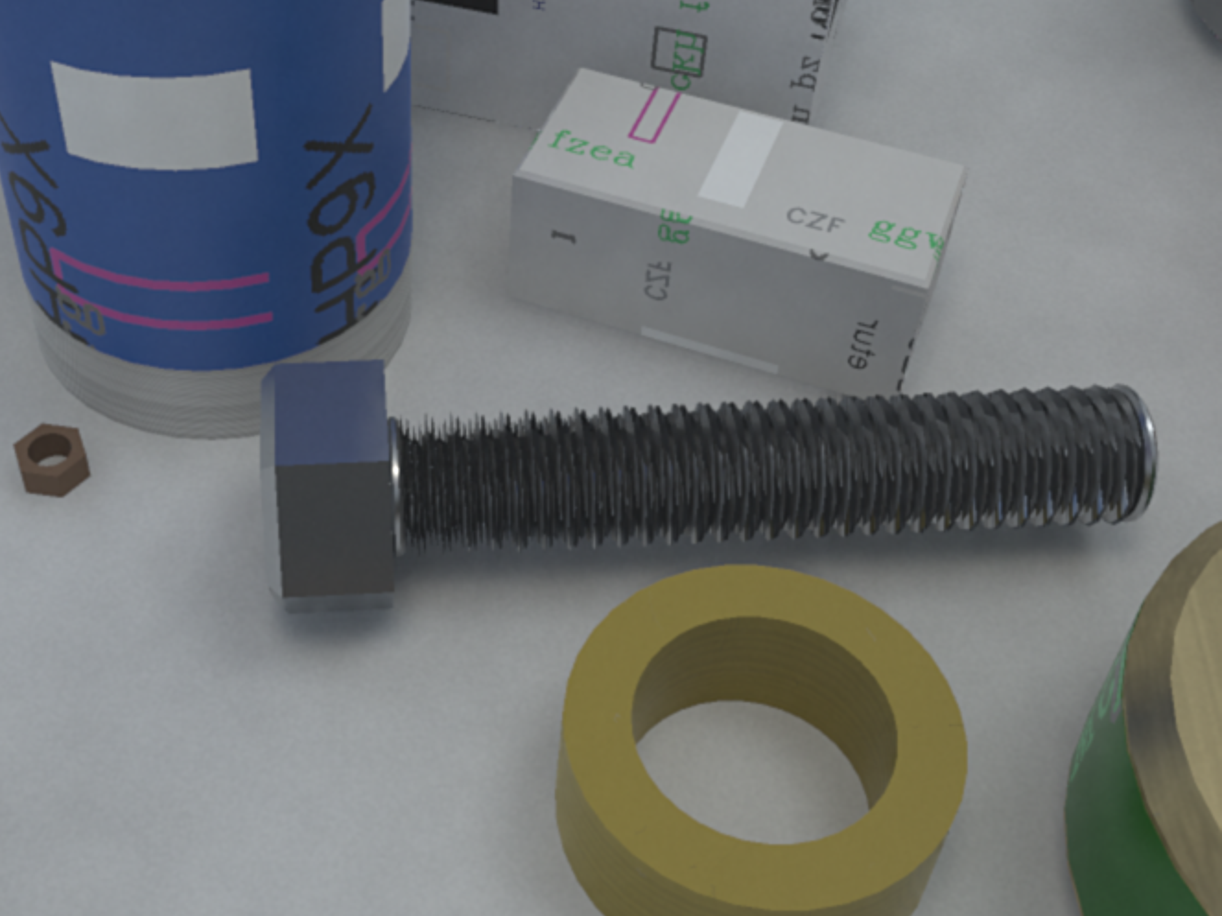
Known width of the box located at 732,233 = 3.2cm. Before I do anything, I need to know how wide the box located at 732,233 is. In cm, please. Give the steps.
Real size ≈ 3.2 cm (from the question)
There's nothing to calculate: the width is 3.2 cm.
